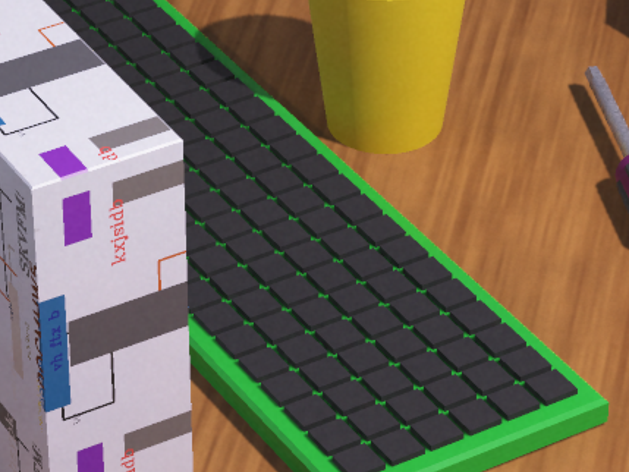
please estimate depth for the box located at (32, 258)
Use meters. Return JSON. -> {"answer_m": 1.21}
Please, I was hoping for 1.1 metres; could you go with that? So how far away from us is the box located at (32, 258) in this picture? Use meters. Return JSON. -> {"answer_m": 1.21}
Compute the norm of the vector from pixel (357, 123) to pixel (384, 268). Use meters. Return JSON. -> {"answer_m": 0.12}
